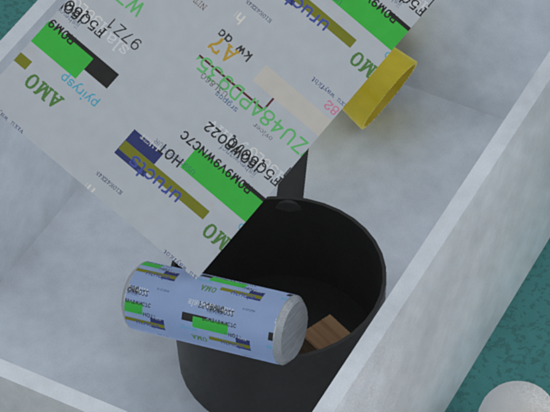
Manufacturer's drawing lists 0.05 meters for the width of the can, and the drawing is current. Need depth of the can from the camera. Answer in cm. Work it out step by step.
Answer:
True size ~ 5.0 cm (given)
Opposite edges: (206, 346), (222, 278)
Size in the image = sqrt((222 - 206)**2 + (346 - 278)**2) = 70 px
Focal length ~ 2210 px
Distance = focal length * true size / size in the image = 2210 * 5.0 / 70 = 157.9 cm
